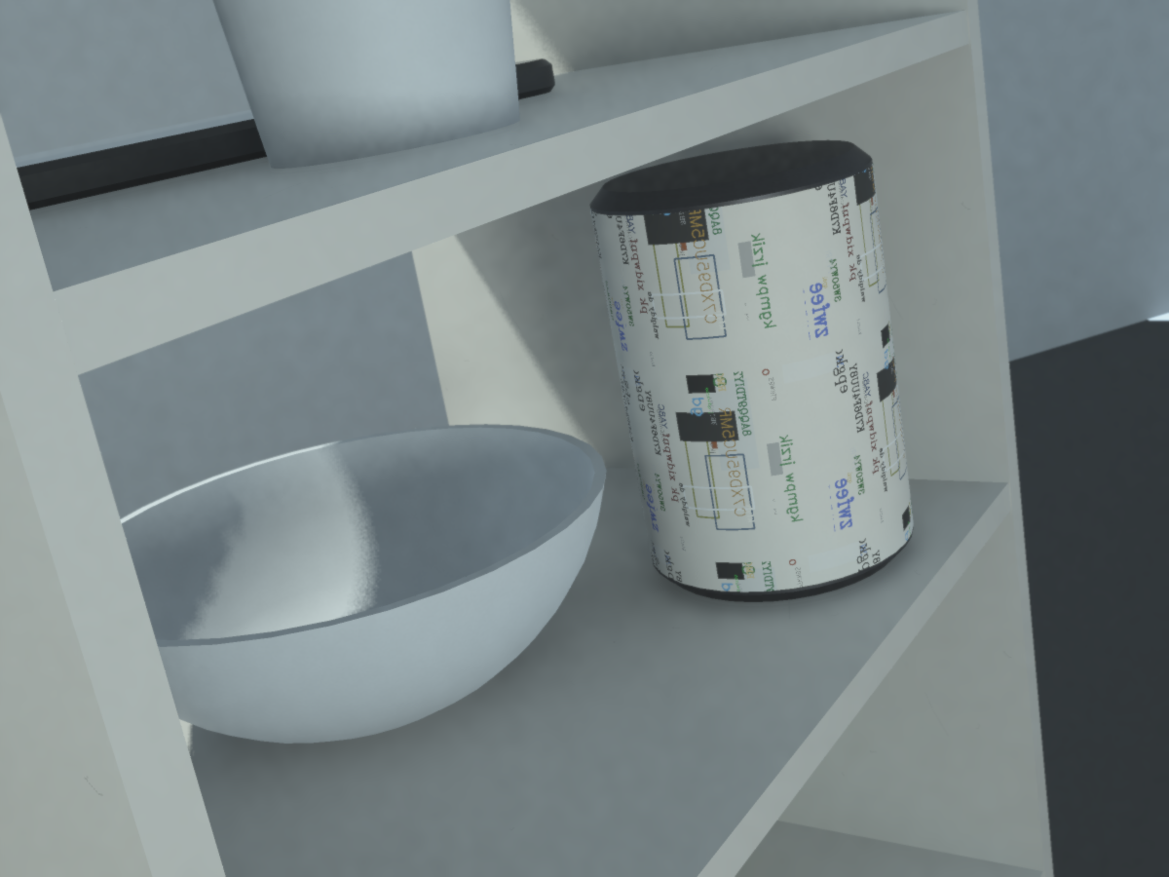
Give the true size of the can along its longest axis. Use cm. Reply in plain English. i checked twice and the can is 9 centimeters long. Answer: I'll go with the given 9 cm.
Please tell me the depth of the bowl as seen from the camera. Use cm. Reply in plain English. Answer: The camera is 29.9 cm from the bowl.
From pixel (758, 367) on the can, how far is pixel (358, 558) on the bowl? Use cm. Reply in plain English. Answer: Straight line: 10.2 cm.
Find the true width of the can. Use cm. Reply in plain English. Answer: 5.3 cm wide.
